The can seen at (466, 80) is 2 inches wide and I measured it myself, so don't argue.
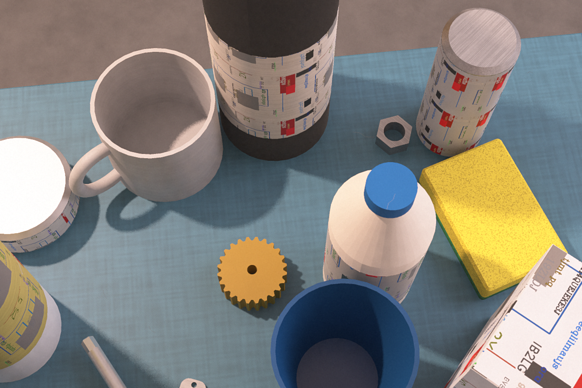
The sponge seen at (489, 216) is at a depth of 25 inches.
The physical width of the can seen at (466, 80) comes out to 2 inches.
